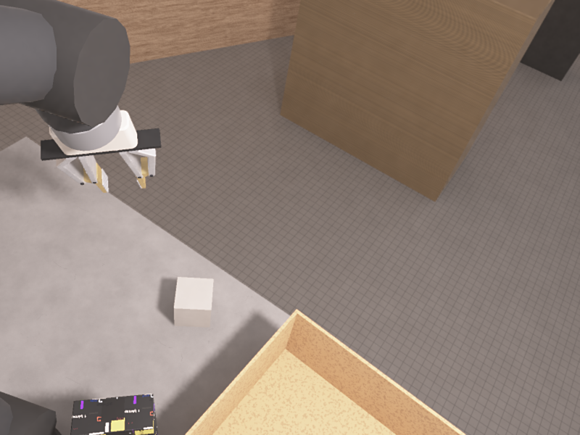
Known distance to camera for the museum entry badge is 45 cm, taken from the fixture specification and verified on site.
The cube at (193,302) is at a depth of 81.1 cm.
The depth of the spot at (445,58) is 196.9 cm.
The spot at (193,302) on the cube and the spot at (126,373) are 14.1 cm apart.
